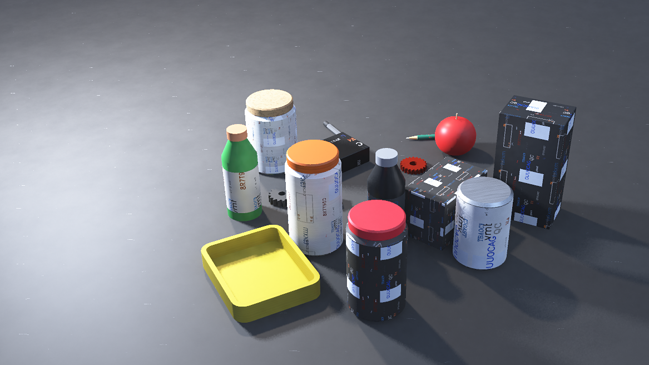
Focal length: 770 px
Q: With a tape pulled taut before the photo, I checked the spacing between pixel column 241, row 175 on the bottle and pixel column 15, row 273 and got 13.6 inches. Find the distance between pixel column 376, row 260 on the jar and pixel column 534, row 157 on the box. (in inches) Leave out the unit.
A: 12.4
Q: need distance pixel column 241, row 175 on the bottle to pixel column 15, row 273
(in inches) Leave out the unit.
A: 13.6
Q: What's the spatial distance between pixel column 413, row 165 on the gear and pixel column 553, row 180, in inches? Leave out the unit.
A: 10.3
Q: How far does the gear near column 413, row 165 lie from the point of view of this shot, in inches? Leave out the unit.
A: 50.6
